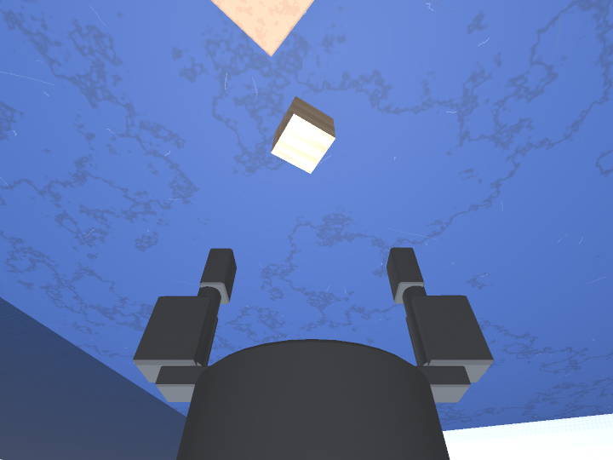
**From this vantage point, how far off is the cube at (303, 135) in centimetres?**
19.1 centimeters

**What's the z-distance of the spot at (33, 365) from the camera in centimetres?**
214.8 centimeters

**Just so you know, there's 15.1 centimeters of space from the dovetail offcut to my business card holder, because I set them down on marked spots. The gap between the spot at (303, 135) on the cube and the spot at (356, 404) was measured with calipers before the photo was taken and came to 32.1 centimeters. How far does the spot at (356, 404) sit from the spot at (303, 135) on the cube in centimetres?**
32.1 centimeters

